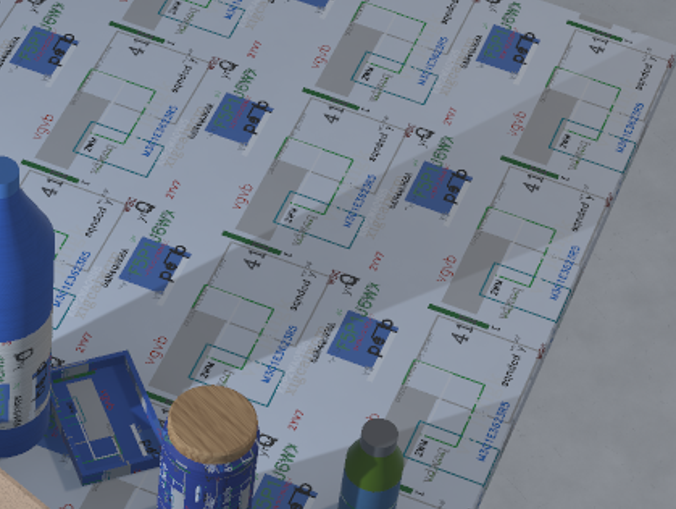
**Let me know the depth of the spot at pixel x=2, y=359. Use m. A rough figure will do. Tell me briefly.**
I'd say 2.4m.

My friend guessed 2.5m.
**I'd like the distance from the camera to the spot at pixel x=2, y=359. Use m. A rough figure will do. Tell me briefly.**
The depth is 2.4m.

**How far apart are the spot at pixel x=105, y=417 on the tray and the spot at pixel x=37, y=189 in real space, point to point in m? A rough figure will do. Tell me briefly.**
Roughly 0.3m in a straight line.

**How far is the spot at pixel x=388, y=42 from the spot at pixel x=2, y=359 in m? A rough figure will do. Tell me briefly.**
Just about 0.6m.

